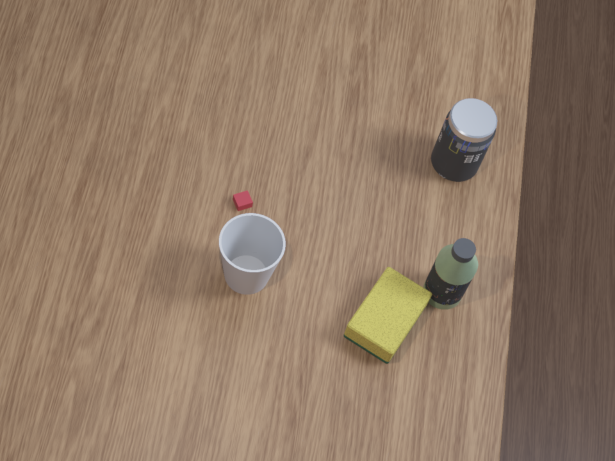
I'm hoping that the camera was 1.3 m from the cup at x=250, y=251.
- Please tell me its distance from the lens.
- 1.67 m.
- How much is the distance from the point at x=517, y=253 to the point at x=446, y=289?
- 1.23 m.
